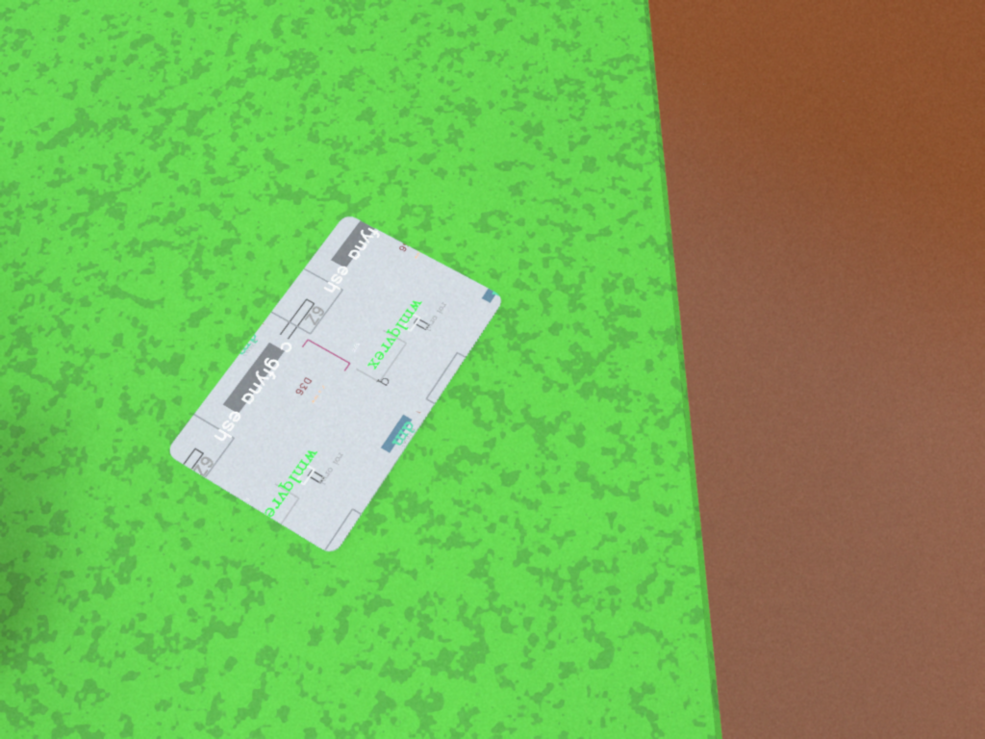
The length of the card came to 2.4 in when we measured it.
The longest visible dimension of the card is 2.4 in.
